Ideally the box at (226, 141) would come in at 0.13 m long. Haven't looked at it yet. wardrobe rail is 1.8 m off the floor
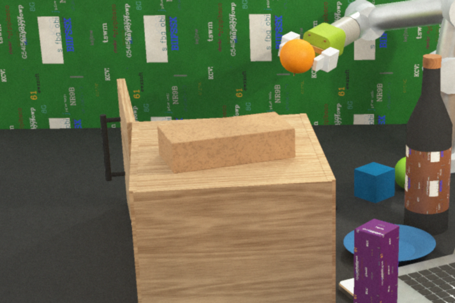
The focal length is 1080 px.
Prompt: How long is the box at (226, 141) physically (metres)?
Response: 0.19

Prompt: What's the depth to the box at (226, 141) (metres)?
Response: 1.46

